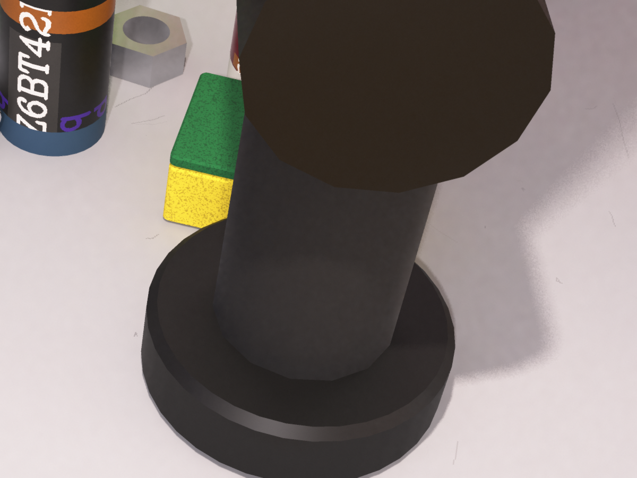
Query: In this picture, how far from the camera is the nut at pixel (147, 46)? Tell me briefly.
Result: Around 0.73 m.
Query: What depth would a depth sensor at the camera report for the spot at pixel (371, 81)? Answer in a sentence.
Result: The camera is 0.45 m from the spot at pixel (371, 81).
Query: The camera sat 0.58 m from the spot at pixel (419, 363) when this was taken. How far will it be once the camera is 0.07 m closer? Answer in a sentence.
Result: It works out to 0.51 m.
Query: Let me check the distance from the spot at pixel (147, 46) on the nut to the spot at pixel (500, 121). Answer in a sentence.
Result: I get 0.31 m.
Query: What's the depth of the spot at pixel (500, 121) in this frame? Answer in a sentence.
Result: The depth is 0.46 m.
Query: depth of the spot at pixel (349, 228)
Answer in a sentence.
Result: It's 0.51 m away.
